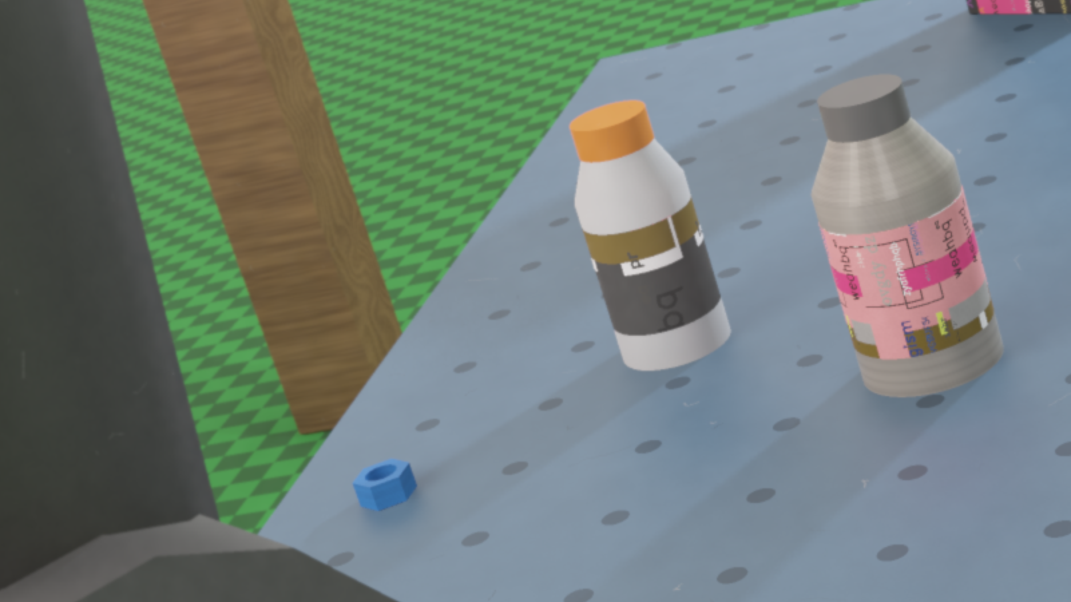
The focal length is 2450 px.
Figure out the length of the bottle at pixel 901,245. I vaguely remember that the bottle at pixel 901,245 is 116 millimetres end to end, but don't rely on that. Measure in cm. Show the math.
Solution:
Depth ≈ 85.0 cm
Endpoints: (856, 80), (940, 391)
Apparent size = √((940 - 856)² + (391 - 80)²) = 322 px
Actual size = depth × apparent size / focal length = 85.0 × 322 / 2450 = 11.2 cm
